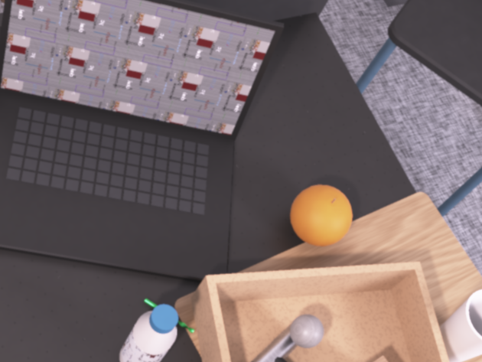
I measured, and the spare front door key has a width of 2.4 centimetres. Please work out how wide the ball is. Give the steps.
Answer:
Depth: about 110.7 cm
Endpoints: (290, 331), (323, 331)
Size in the image = 323 - 290 = 33 px
Focal length: about 890 px
Actual size = depth * size in the image / focal length = 110.7 * 33 / 890 = 4.1 cm
